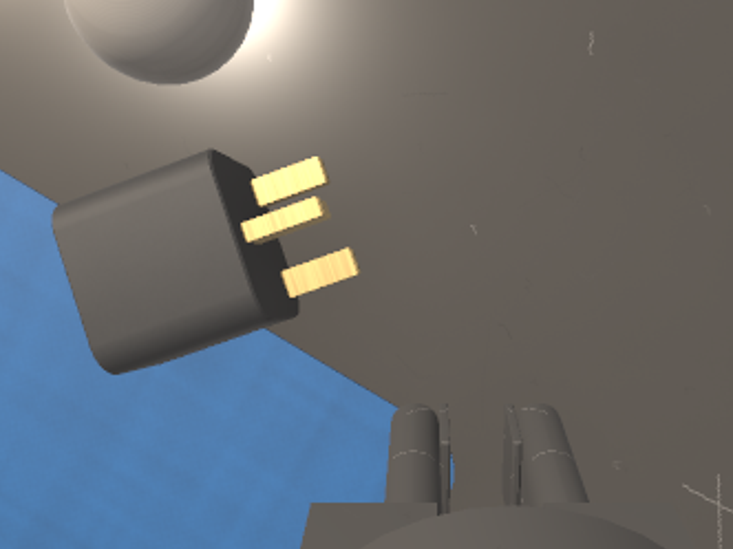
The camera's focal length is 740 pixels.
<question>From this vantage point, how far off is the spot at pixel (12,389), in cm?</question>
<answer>Estimated at 18.9 centimetres.</answer>
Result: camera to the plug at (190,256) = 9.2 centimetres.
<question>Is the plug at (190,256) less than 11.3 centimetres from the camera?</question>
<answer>Yes</answer>
